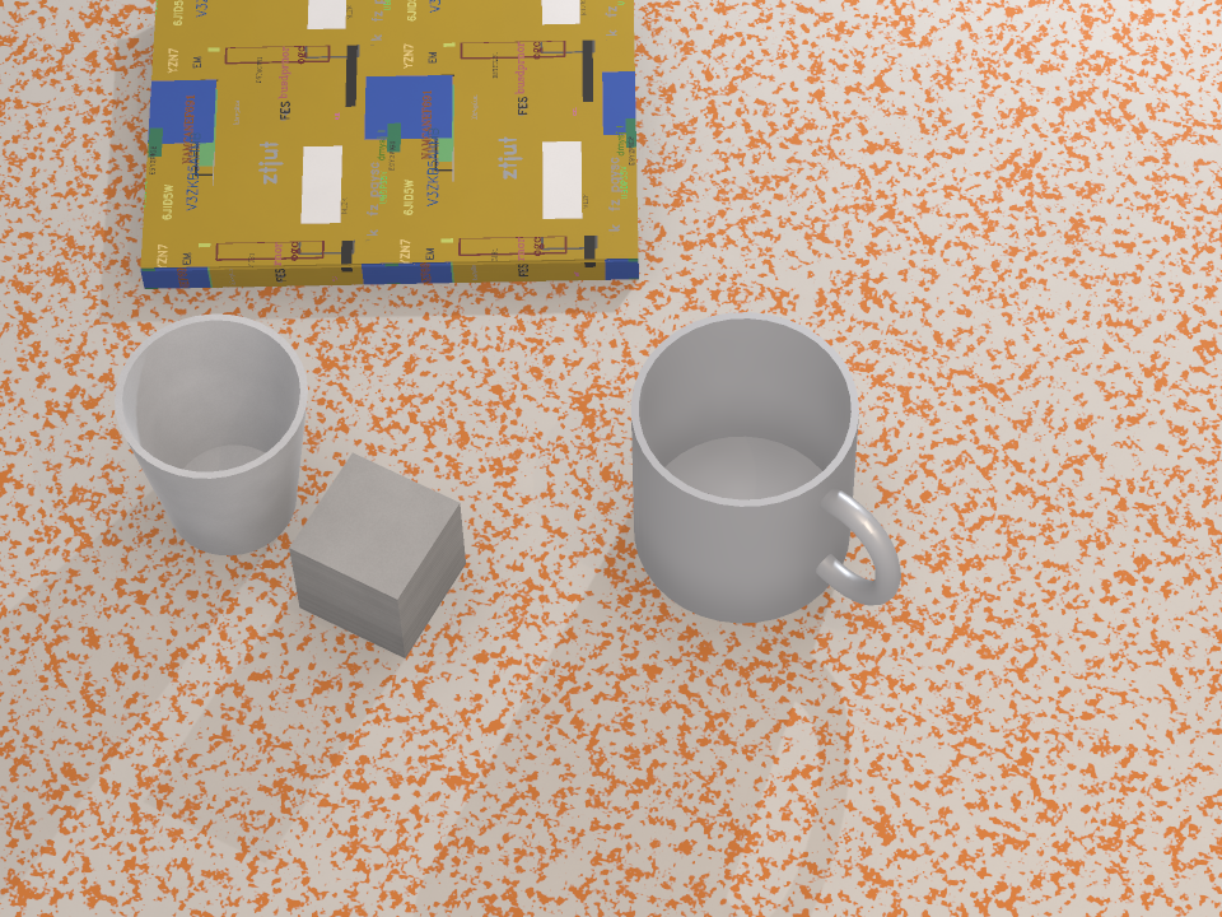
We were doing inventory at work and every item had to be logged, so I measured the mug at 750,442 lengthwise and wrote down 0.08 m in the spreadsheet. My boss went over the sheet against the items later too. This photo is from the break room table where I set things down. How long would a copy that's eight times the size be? That would be 0.64 m.
